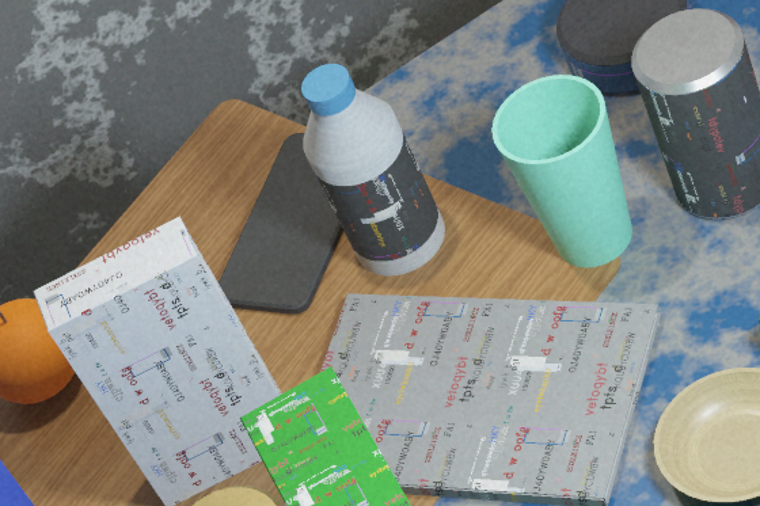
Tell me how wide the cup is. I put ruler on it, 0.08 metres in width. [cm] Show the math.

Physical size ≈ 8.0 cm (given)
So the width is 8.0 cm.
